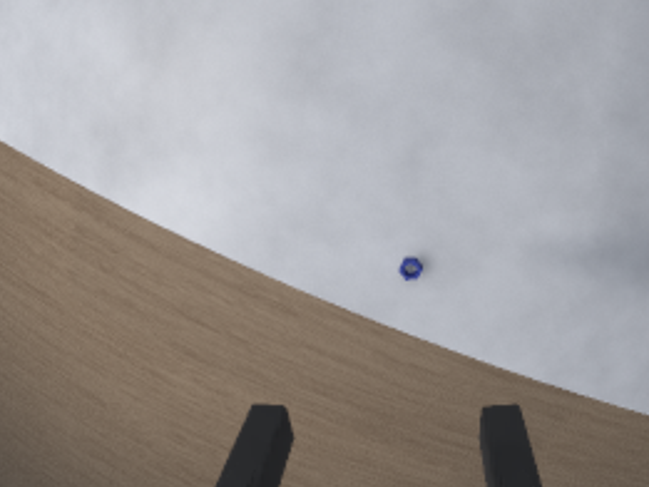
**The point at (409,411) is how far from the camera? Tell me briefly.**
Approximately 45.5 inches.

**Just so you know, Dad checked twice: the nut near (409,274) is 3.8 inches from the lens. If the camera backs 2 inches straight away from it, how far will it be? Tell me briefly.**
That comes to 5.8 inches.

